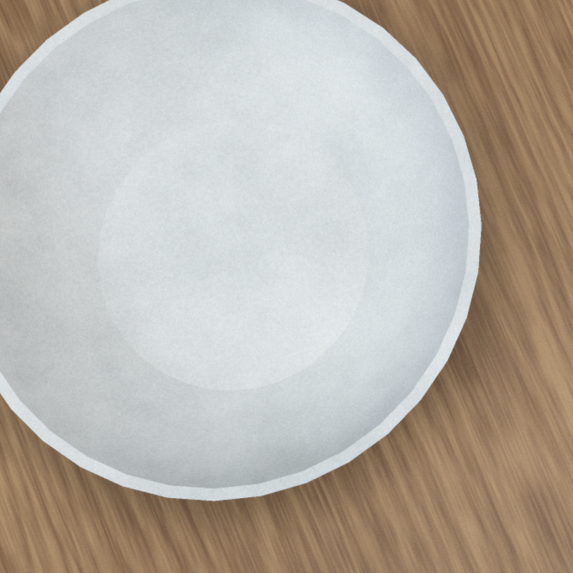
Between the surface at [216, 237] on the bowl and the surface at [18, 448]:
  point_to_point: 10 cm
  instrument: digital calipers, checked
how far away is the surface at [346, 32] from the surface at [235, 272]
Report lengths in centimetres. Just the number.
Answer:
9
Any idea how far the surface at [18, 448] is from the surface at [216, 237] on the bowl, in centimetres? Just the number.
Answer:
10
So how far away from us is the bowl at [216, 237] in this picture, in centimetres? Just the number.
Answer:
98
